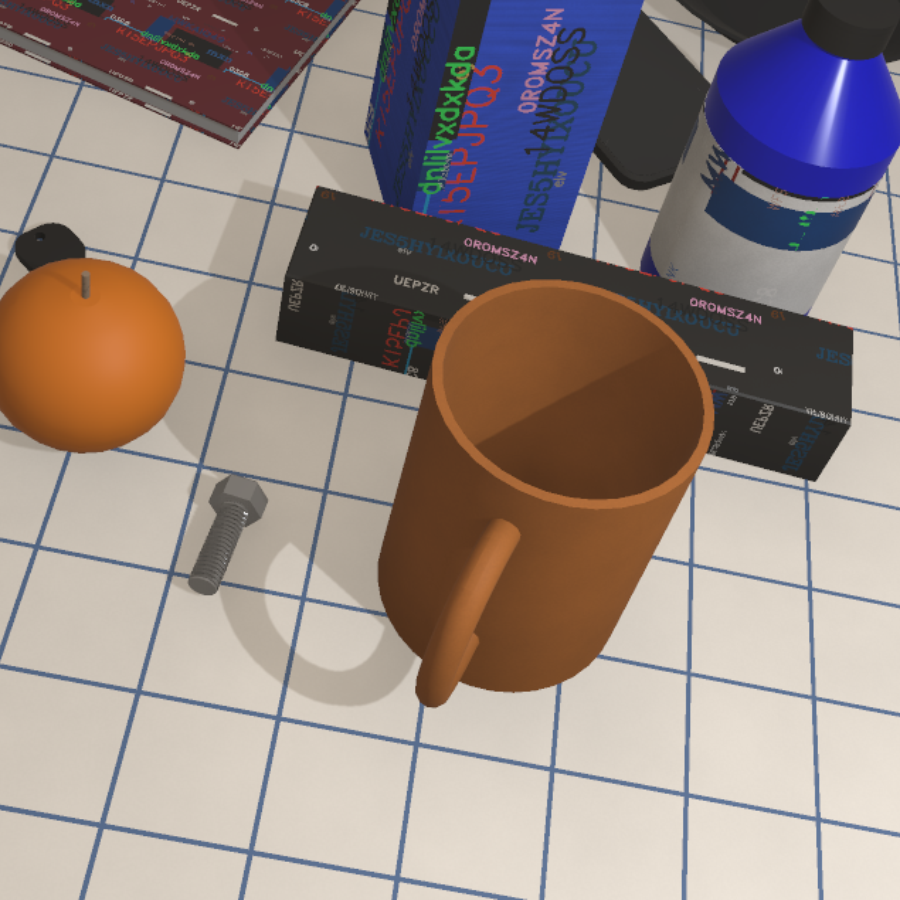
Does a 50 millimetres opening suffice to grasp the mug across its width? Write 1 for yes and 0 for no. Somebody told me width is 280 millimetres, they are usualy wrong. 0
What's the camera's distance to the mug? 516 millimetres
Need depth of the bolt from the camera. 499 millimetres
